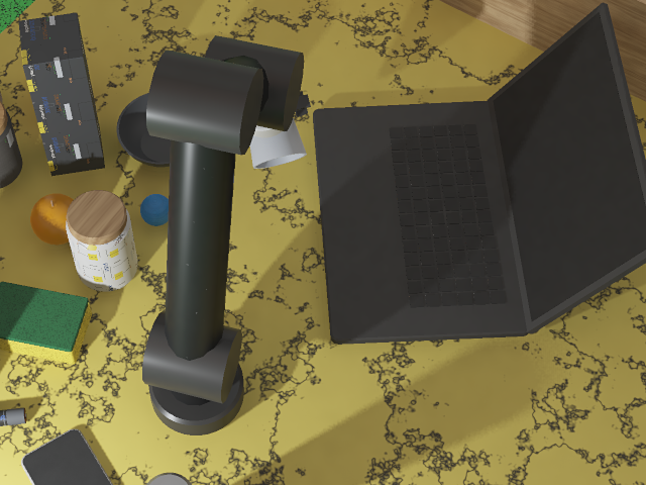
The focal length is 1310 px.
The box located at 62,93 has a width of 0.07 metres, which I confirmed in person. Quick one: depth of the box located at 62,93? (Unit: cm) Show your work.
Physical size ≈ 7.0 cm (from the question)
Opposite edges: (32, 100), (91, 88)
Size in pixels = √((91 − 32)² + (100 − 88)²) = 60 px
Depth = focal length × physical size ÷ size in pixels = 1310 × 7.0 ÷ 60 = 152.8 cm
